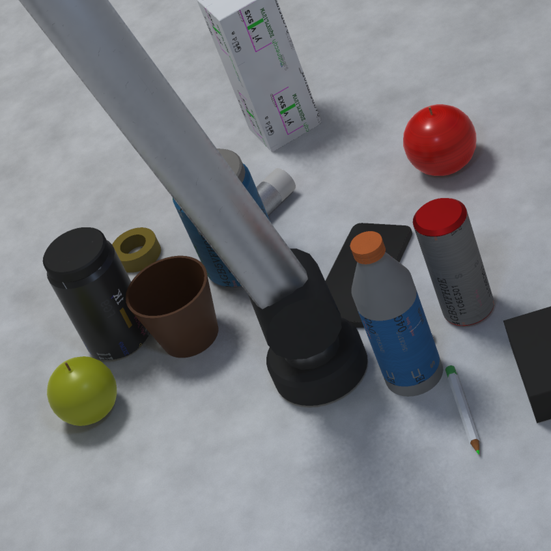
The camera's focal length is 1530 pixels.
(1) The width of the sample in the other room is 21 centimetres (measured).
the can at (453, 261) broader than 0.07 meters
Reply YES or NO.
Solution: NO
